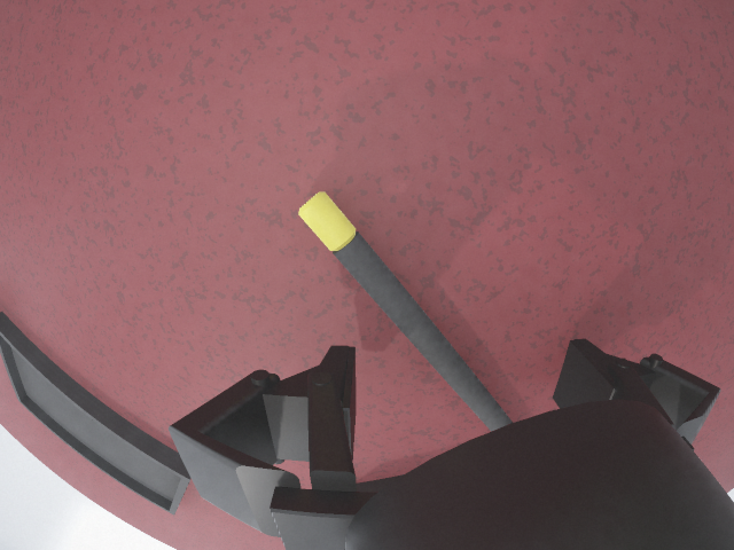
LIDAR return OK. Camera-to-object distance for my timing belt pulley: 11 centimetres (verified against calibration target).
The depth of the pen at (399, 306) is 9 centimetres.
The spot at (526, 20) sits 6 centimetres from the camera.
